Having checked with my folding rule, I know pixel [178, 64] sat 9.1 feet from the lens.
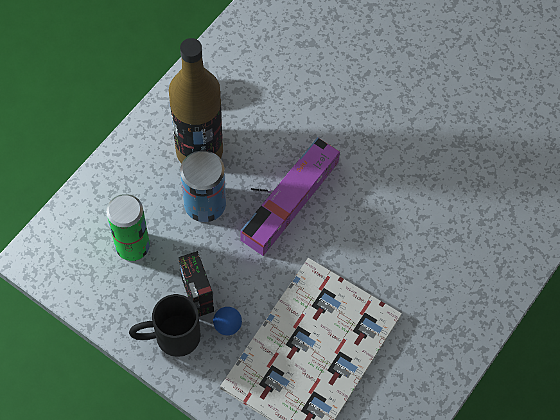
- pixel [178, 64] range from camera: 9.1 feet
